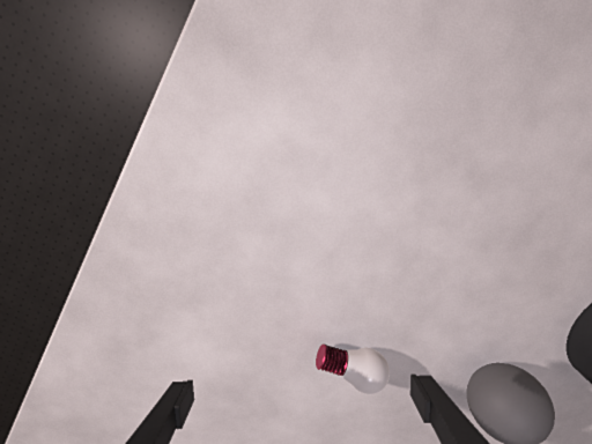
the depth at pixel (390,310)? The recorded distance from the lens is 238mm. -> 238mm
